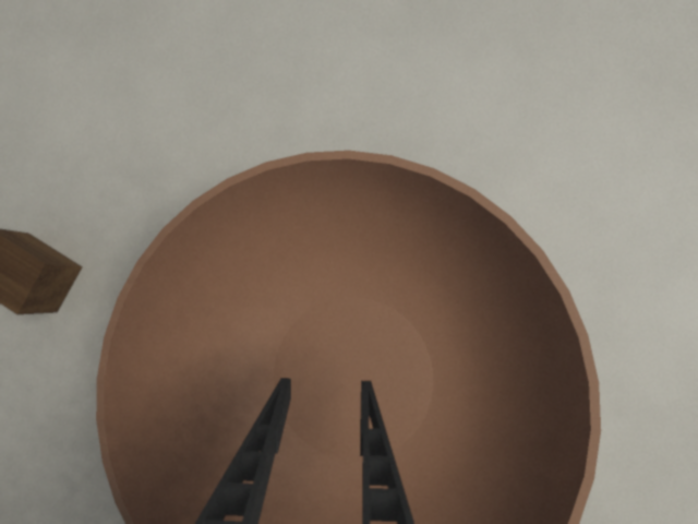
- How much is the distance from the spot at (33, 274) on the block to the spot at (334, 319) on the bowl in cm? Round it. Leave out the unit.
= 13
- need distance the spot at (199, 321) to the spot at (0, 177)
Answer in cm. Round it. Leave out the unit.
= 14
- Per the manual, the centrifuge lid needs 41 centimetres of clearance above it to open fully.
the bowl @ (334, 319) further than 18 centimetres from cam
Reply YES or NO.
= YES
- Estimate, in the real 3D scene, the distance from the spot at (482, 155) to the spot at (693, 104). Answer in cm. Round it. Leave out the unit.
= 9
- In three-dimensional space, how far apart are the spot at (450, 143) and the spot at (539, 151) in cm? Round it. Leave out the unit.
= 4
